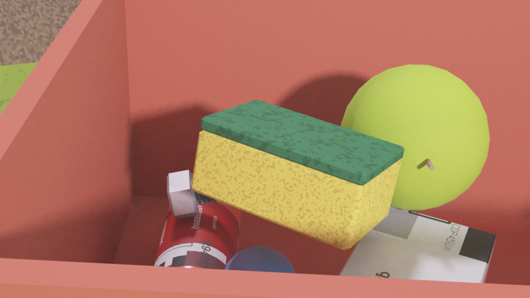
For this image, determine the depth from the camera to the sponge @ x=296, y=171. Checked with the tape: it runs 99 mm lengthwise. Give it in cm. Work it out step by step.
True span ≈ 9.9 cm (given)
Edges: (198, 141), (390, 203)
Apparent span = √((390 - 198)² + (203 - 141)²) = 202 px
Focal length ≈ 750 px
Depth = focal length · true span / apparent span = 750 · 9.9 / 202 = 36.8 cm
